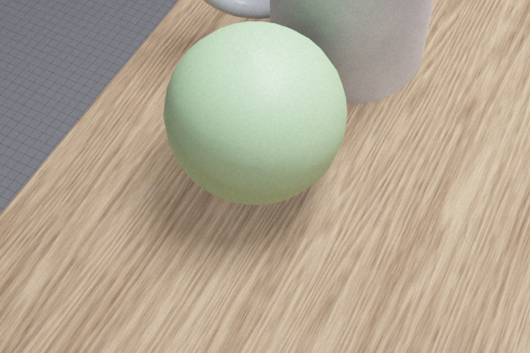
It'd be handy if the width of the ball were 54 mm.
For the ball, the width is 64 mm.
